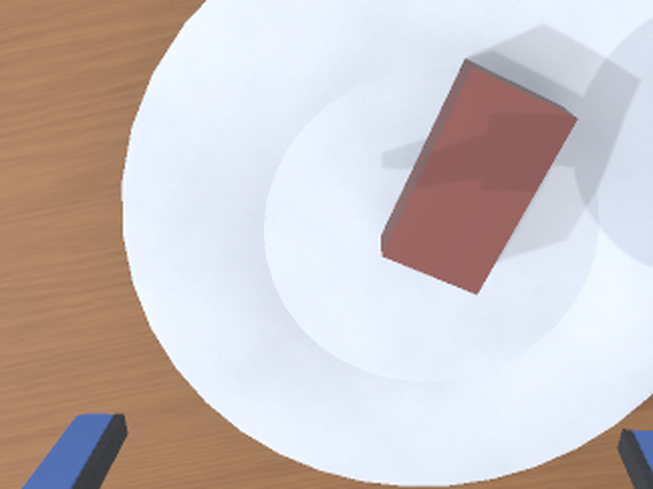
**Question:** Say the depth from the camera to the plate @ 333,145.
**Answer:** 23cm

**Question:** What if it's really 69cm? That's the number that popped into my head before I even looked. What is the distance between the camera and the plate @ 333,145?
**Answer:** 23cm

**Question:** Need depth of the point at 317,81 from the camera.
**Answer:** 22cm

